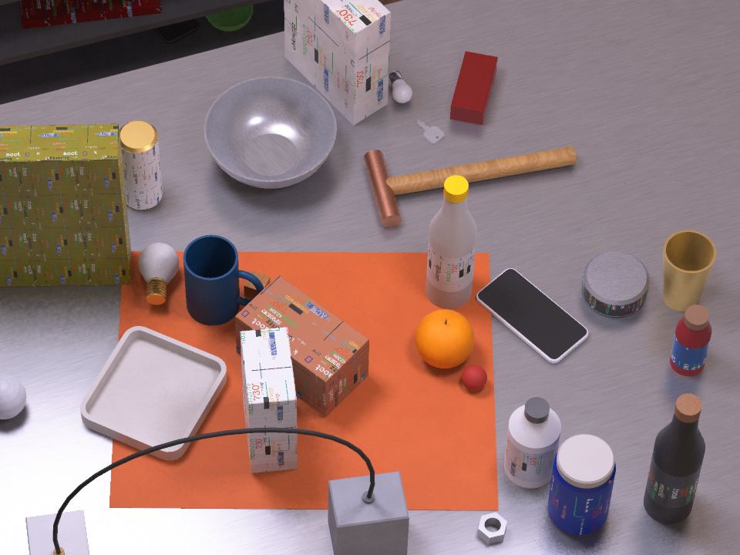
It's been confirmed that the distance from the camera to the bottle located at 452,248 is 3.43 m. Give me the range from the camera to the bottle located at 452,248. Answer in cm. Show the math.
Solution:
Depth = 343.0 cm (given)
No estimate is needed, so the answer is 343.0 cm.
